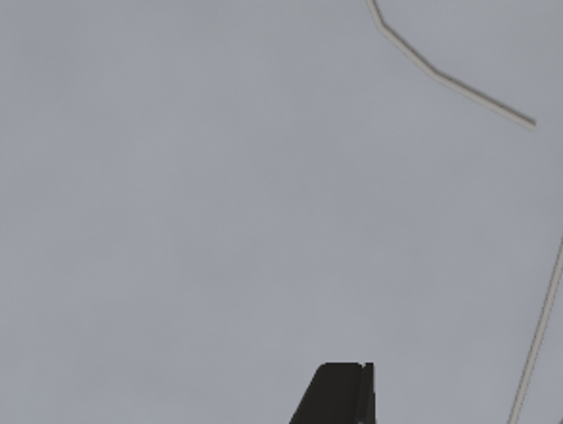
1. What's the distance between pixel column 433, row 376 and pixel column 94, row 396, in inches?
Approximately 5.5in.
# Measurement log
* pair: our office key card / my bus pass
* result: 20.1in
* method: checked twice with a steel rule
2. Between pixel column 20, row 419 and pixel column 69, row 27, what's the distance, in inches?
Approximately 6.4in.
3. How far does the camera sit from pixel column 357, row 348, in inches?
Approximately 13.7in.
